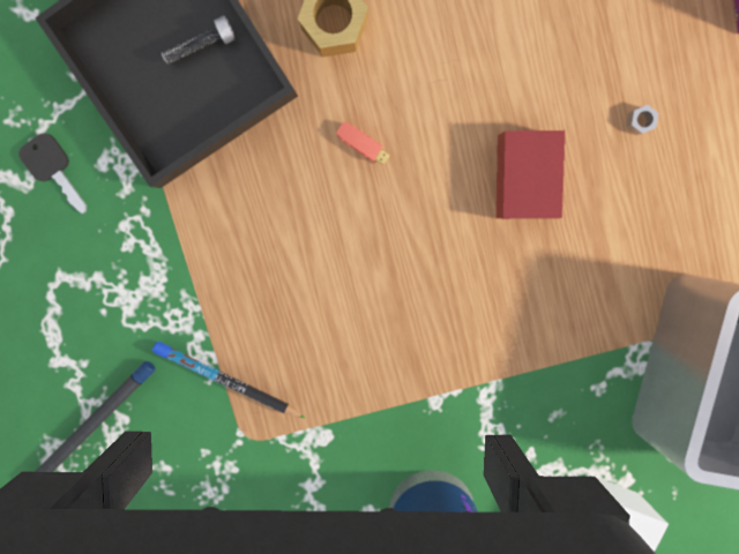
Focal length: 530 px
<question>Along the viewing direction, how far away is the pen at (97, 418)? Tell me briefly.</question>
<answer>0.371 metres or so.</answer>
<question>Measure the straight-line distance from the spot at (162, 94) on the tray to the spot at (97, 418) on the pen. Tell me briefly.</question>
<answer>Roughly 0.229 metres.</answer>
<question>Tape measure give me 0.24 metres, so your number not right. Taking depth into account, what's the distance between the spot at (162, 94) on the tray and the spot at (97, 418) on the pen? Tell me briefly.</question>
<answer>It comes to 0.24 metres.</answer>
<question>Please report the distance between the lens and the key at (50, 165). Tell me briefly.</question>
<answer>The depth is 0.371 metres.</answer>
